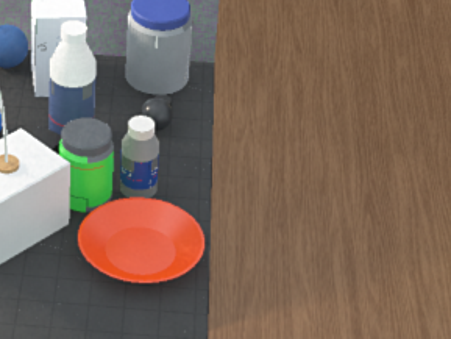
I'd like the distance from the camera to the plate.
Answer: Roughly 1.89 m.
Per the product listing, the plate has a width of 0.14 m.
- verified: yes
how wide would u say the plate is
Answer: 0.14 m.
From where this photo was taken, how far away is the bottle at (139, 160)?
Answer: Roughly 1.91 m.
